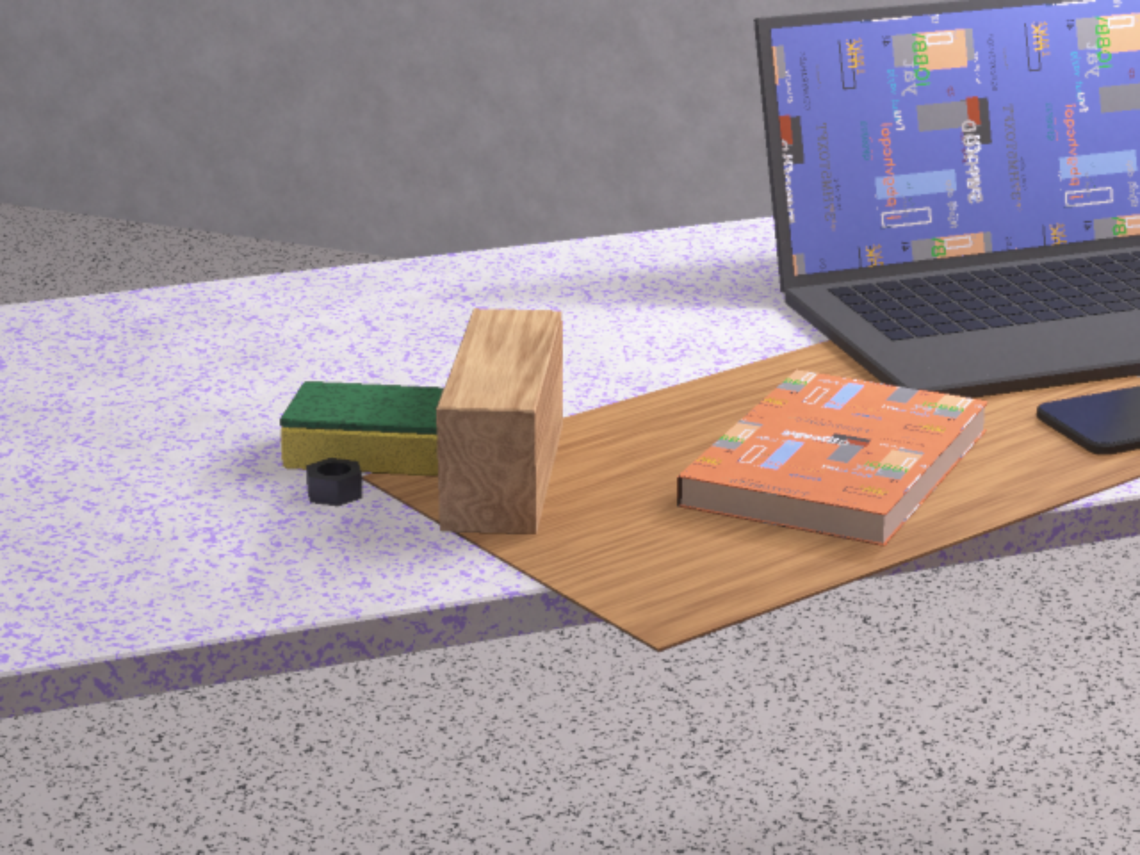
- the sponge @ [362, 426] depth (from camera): 160 cm.
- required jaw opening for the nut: 3 cm.
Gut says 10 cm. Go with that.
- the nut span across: 3 cm.
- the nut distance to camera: 156 cm.
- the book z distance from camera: 158 cm.
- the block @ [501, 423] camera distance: 150 cm.
